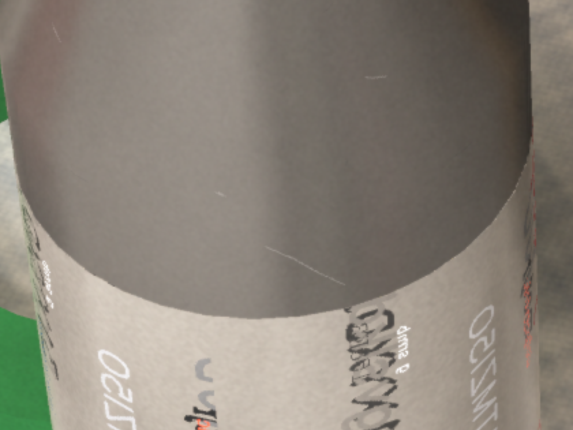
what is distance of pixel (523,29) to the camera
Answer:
about 52.6 cm
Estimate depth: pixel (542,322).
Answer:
about 67.8 cm
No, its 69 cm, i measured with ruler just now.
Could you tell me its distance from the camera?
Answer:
69 cm
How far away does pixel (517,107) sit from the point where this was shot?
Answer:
about 53.8 cm
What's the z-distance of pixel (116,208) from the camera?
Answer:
about 52.7 cm
